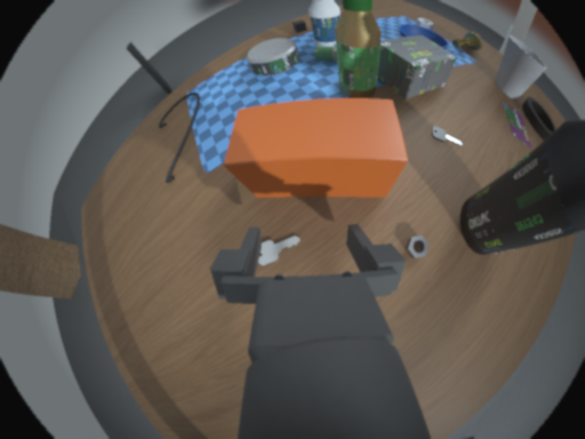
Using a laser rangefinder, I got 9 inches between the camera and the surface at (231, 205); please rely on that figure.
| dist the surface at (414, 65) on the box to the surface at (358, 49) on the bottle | 3 inches. |
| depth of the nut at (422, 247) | 7 inches. |
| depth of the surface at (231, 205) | 9 inches. |
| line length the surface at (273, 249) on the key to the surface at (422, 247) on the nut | 6 inches. |
